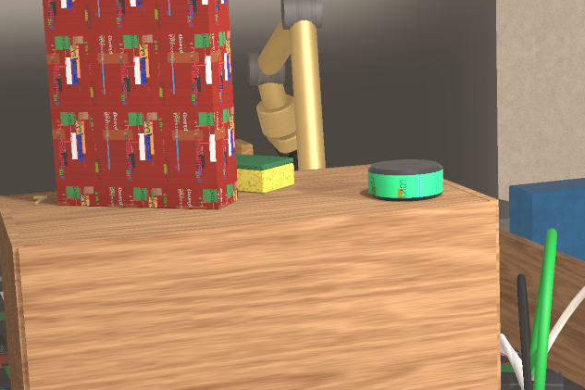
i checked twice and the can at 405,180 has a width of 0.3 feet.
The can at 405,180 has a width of 0.3 feet.
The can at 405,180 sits 5 feet from the camera.
